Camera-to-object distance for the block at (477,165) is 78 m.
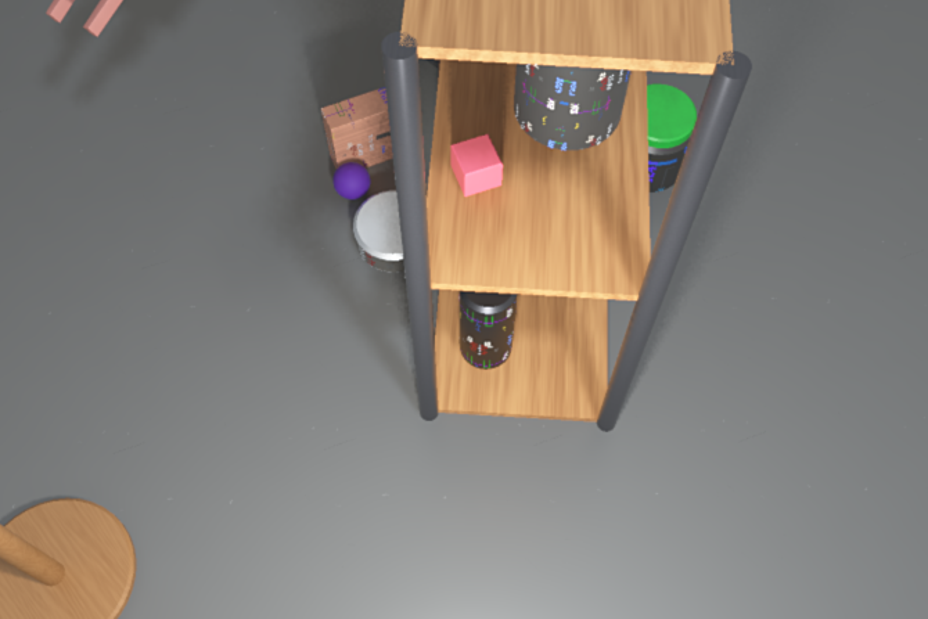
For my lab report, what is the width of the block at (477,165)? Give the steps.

78 m can't be right, so I'll go by the picture.
Depth: about 78.4 cm
Edges: (454, 172), (498, 158)
Apparent span = sqrt((498 - 454)^2 + (172 - 158)^2) = 46 px
Focal length: about 1030 px
Real span = depth * apparent span / focal length = 78.4 * 46 / 1030 = 3.5 cm
